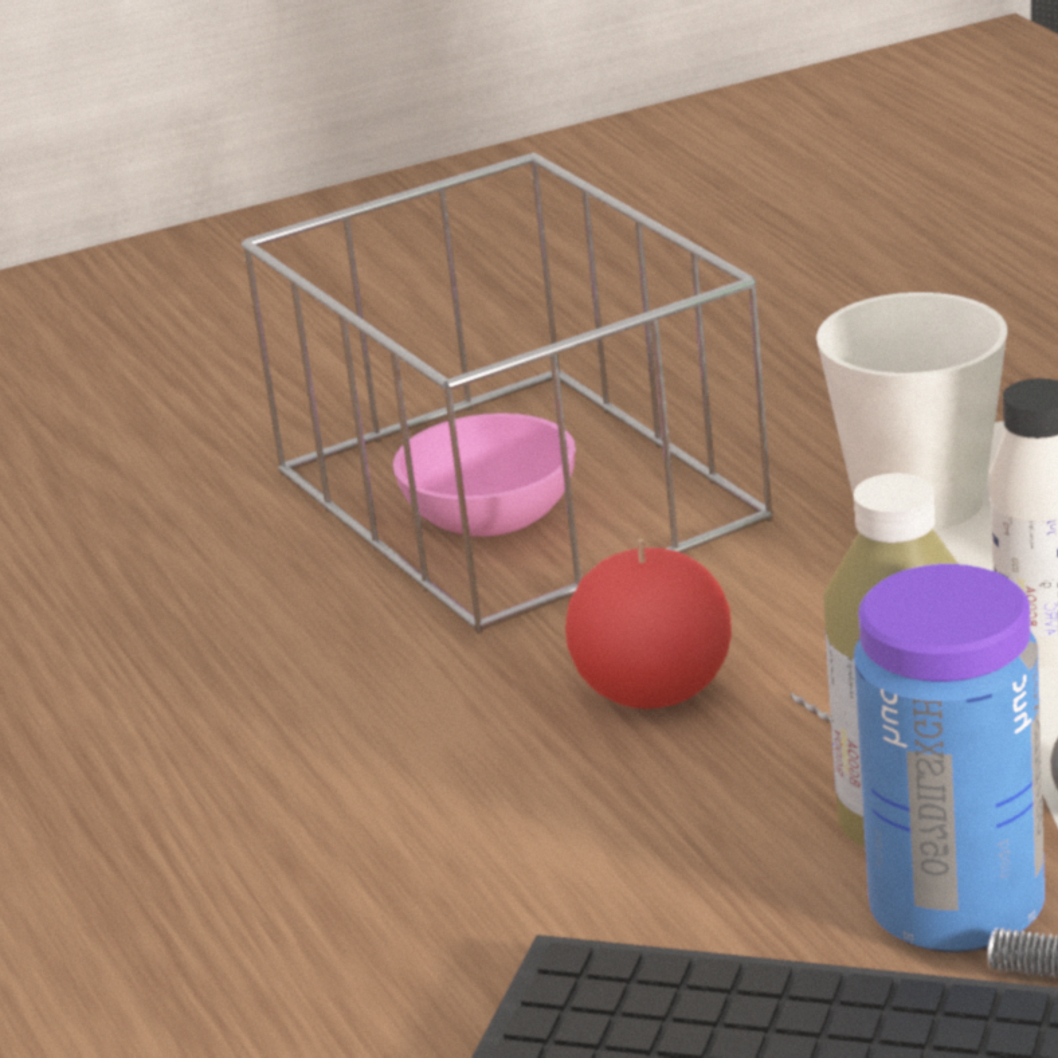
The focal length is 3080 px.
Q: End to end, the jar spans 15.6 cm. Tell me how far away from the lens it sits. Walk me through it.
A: Physical span ≈ 15.6 cm (your figure)
Edge pixels: (944, 564), (954, 952)
Span in the image = sqrt((954 - 944)^2 + (952 - 564)^2) = 388 px
Distance from the camera = focal length * physical span / span in the image = 3080 * 15.6 / 388 = 123.8 cm
